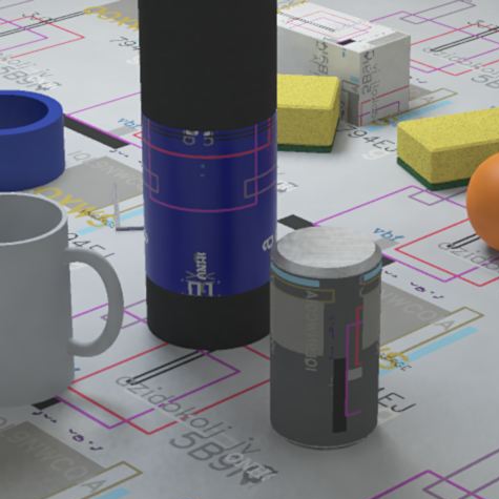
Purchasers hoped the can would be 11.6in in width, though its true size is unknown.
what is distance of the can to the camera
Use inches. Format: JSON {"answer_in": 47.1}
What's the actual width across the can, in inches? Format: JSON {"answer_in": 2.6}
